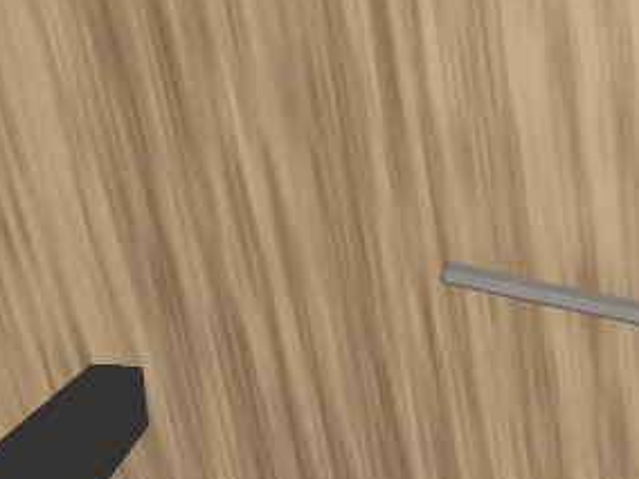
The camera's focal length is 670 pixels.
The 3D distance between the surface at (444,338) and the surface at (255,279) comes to 0.062 metres.
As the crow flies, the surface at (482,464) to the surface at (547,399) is 0.031 metres.
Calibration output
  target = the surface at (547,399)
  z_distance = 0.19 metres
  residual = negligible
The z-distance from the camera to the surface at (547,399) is 0.19 metres.
